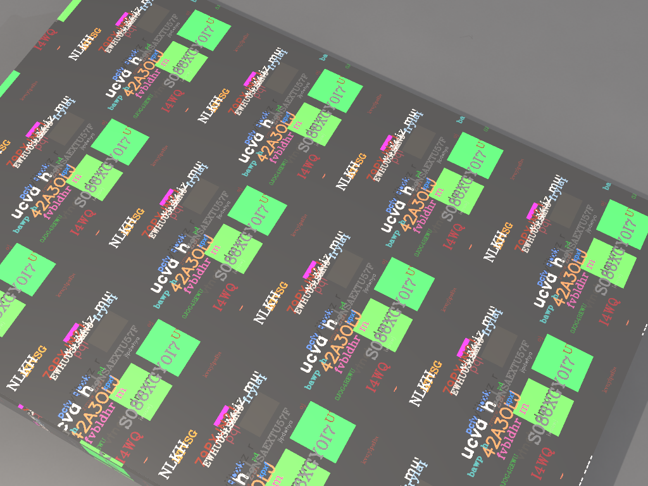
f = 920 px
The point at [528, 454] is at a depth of 29.1 cm.
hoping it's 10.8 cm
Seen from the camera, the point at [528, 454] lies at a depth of 29.1 cm.
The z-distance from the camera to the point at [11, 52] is 38.3 cm.
